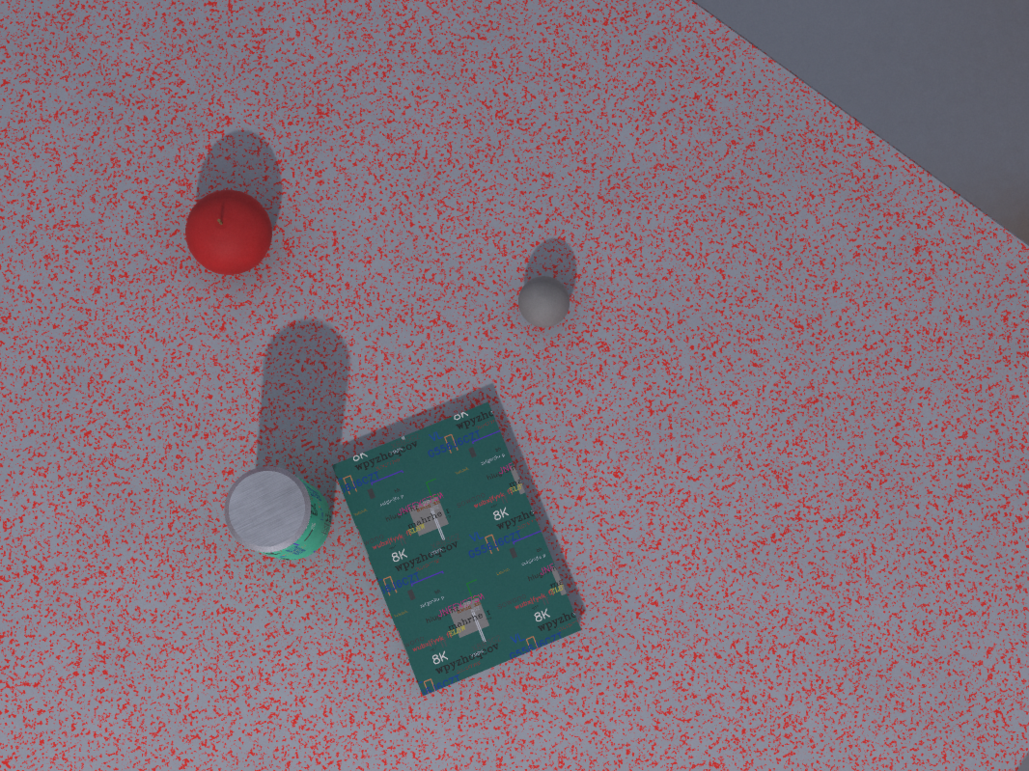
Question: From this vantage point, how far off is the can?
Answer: 1.39 metres

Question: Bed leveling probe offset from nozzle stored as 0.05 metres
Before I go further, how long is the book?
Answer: 0.2 metres

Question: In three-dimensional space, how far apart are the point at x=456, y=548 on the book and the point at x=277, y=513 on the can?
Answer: 0.17 metres

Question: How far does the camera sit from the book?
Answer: 1.5 metres

